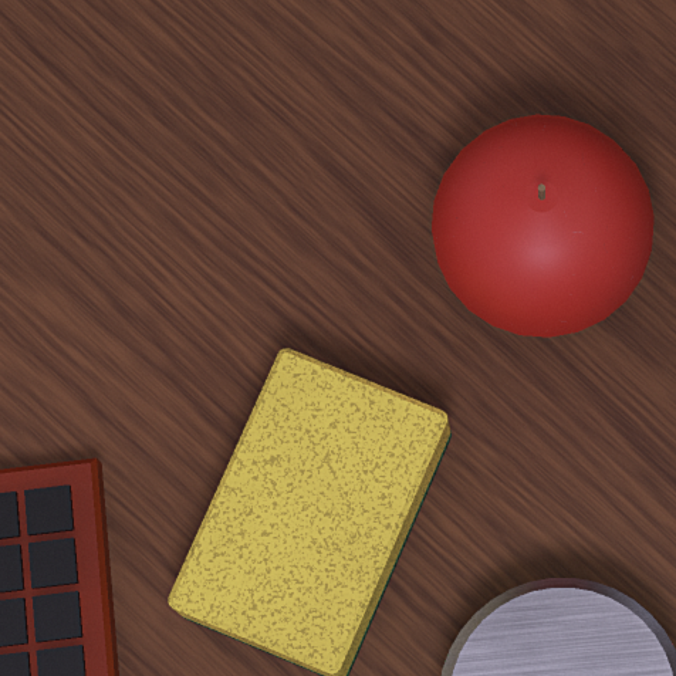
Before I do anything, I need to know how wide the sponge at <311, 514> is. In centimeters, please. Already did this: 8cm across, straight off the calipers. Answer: 8cm
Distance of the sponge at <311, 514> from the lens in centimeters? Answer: 101.6cm
